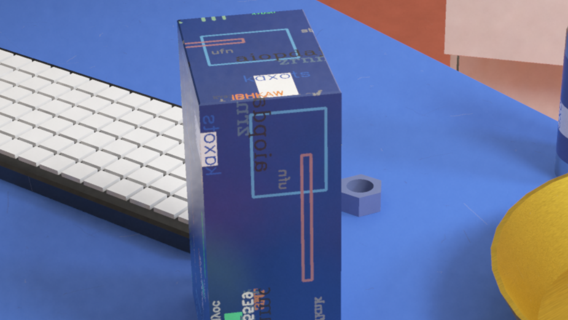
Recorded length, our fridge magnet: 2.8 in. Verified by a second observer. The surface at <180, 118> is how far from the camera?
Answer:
approximately 37.8 in
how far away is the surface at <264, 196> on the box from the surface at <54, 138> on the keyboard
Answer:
approximately 12 in
